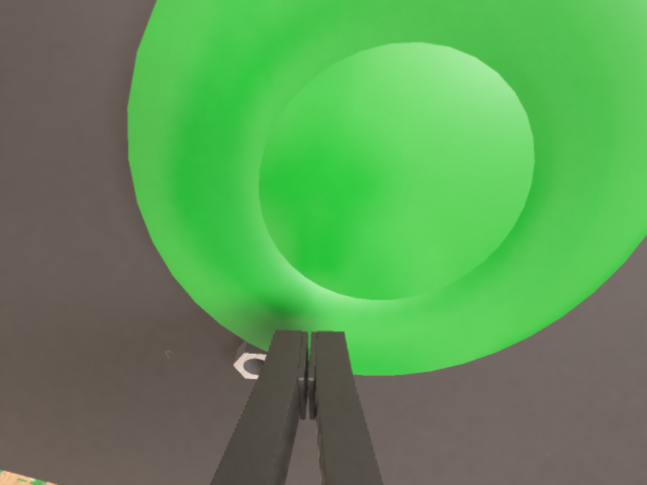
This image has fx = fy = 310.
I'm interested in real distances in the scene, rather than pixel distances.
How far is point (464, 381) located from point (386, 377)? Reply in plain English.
The Euclidean distance from point (464, 381) to point (386, 377) measures 43 mm.
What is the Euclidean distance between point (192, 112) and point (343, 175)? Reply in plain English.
Straight-line distance, point (192, 112) to point (343, 175): 49 mm.
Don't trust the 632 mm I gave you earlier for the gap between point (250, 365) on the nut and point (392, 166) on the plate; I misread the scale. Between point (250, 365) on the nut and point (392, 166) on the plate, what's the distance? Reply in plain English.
The vector from point (250, 365) on the nut to point (392, 166) on the plate has a length of 118 mm.
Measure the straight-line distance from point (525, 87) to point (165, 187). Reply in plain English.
Measured point to point, point (525, 87) and point (165, 187) are 111 mm apart.
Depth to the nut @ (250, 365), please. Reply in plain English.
The depth of the nut @ (250, 365) is 156 mm.
